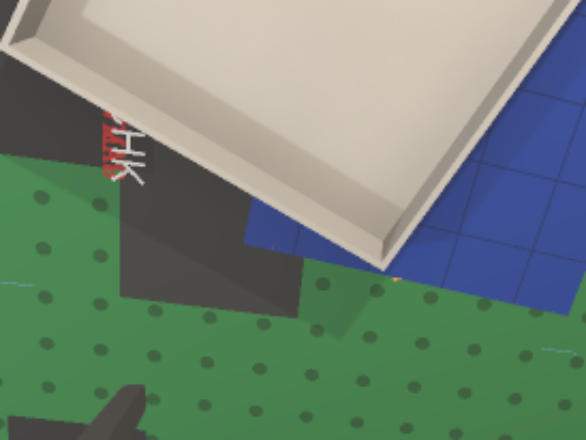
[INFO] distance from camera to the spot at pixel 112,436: 12.8 cm.
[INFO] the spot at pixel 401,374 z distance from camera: 49.4 cm.
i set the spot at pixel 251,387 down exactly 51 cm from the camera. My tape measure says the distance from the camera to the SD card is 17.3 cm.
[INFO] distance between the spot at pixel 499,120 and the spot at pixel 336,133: 9.6 cm.
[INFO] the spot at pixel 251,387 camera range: 51 cm.
